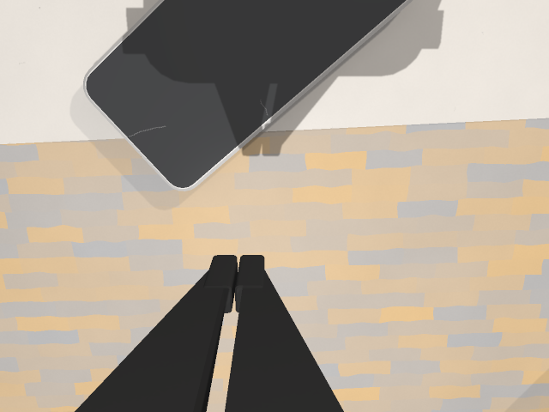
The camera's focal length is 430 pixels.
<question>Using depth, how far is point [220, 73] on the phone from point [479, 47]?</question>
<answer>roughly 11.5cm</answer>
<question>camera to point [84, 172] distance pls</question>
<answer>roughly 20.9cm</answer>
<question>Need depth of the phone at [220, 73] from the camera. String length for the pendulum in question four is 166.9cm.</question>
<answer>roughly 18.8cm</answer>
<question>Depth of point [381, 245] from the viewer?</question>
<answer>roughly 21.9cm</answer>
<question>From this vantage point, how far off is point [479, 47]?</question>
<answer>roughly 19.2cm</answer>
